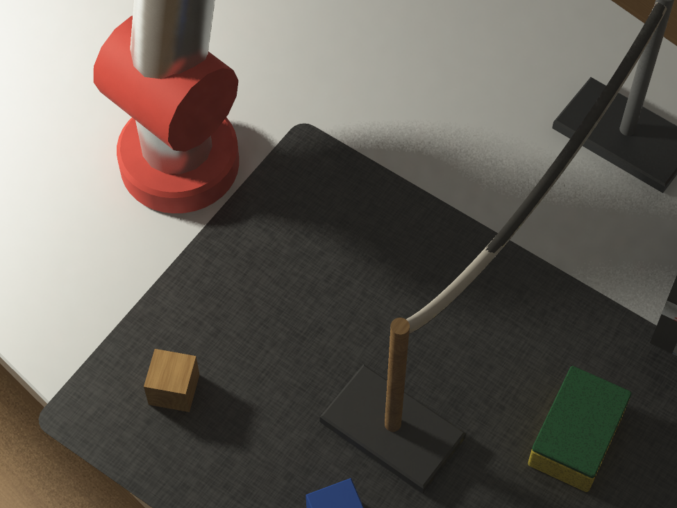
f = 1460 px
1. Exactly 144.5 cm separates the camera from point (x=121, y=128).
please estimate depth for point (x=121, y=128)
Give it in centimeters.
144.5 cm
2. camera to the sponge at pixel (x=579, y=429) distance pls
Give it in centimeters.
~123.8 cm
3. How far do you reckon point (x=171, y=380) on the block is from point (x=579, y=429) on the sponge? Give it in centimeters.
~35.1 cm
